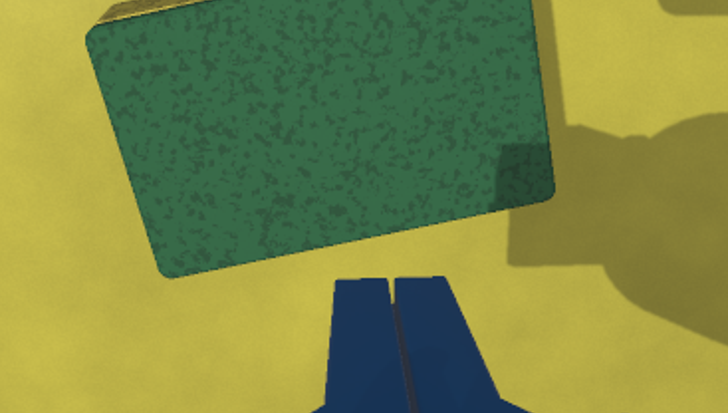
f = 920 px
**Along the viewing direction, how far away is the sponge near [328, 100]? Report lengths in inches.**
9.4 inches

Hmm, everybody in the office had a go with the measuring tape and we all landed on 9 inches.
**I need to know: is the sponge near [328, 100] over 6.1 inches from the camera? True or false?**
true

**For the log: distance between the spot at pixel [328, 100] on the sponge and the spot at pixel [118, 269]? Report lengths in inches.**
3.7 inches

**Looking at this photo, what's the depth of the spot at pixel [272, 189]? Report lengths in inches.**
9.3 inches

